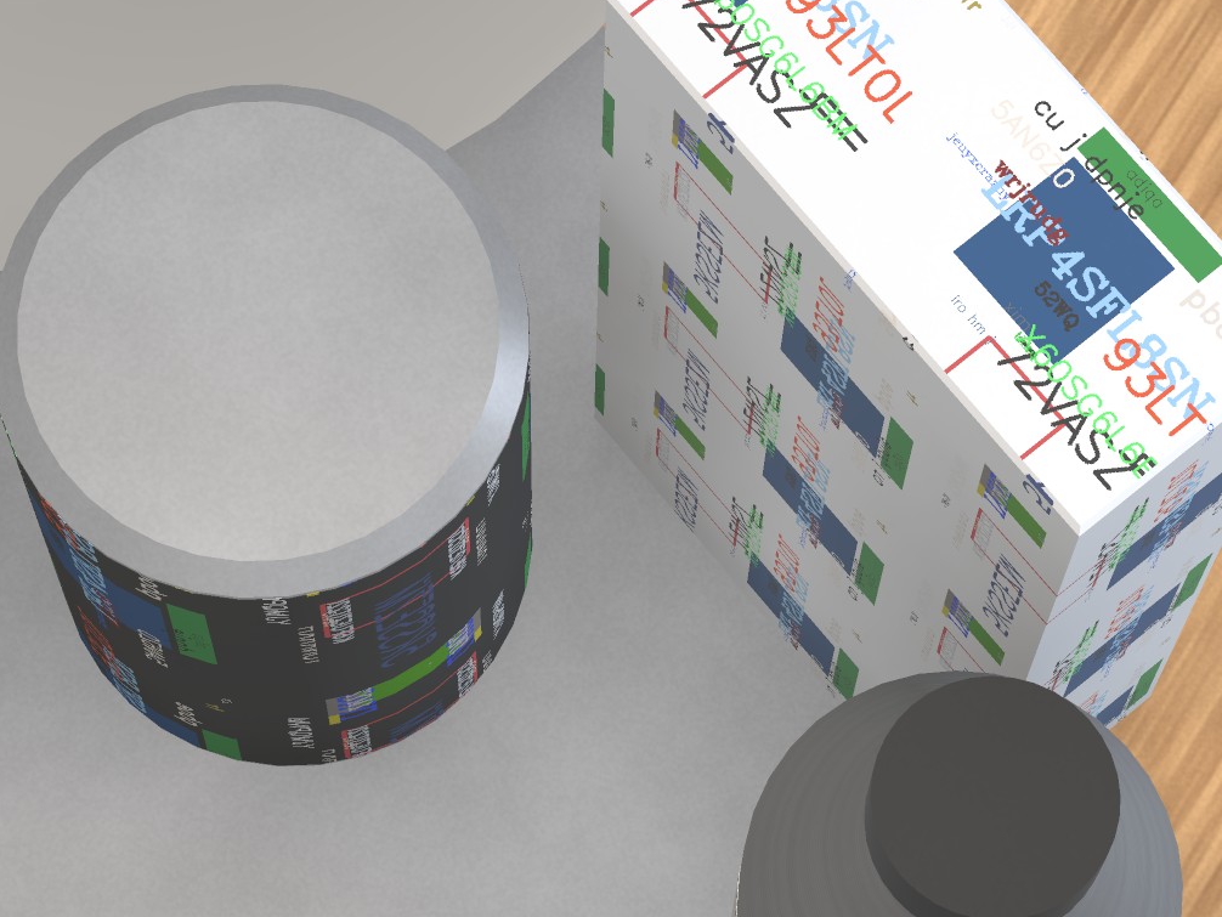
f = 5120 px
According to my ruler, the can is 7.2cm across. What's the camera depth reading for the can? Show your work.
Actual span ≈ 7.2 cm, as given
Opposite edges: (4, 428), (529, 422)
Span in the image = sqrt((529 - 4)^2 + (428 - 422)^2) = 525 px
Depth = focal length * actual span / span in the image = 5120 * 7.2 / 525 = 70.2 cm
